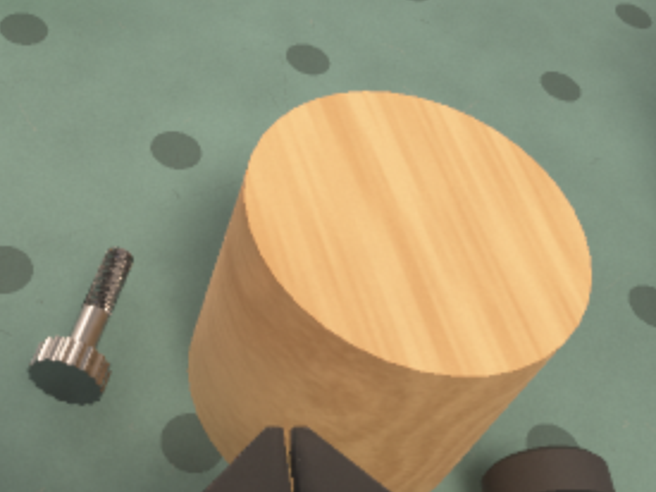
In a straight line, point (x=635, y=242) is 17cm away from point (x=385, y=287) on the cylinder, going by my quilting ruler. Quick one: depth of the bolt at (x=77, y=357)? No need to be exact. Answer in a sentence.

It's 23cm away.

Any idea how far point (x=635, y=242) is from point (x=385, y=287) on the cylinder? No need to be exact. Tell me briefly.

Using the given value, 17cm.

